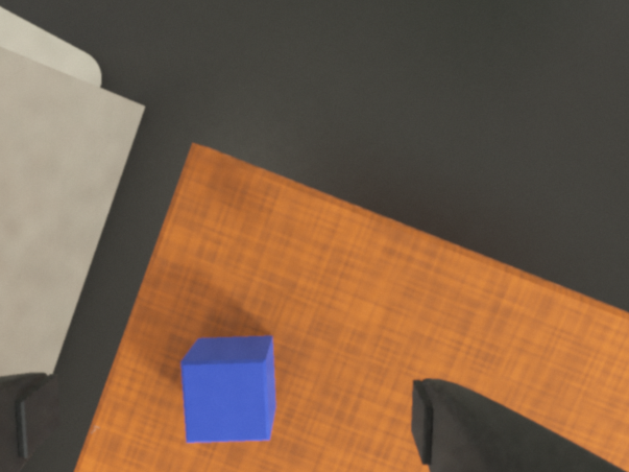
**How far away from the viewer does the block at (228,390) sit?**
0.163 meters

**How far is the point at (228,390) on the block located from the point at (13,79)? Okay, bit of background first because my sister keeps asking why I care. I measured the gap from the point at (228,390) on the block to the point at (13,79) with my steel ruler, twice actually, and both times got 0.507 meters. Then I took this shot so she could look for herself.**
0.507 meters

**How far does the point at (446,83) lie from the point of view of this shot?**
0.912 meters

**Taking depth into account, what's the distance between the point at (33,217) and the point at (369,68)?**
0.565 meters

